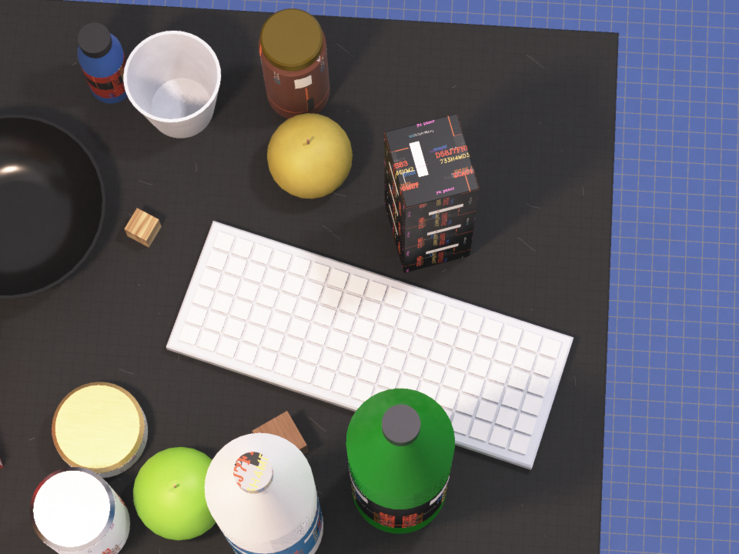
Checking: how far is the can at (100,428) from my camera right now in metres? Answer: 1.78 m
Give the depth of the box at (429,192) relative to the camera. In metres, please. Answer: 1.65 m
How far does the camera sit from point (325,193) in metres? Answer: 1.84 m
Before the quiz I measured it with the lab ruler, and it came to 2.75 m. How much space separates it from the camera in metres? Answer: 2.75 m
